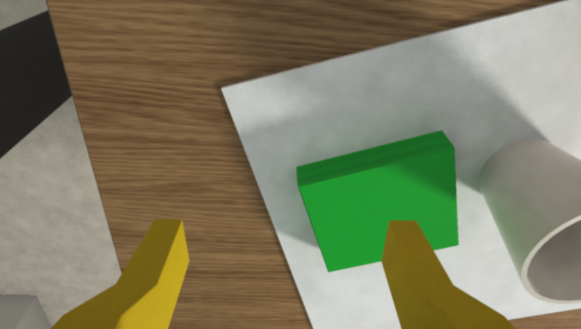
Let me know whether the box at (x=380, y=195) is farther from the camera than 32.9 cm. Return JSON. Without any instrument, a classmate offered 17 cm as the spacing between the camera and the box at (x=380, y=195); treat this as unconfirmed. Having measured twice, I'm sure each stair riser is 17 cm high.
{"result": false}
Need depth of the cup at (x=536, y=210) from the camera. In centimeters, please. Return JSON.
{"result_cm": 19}
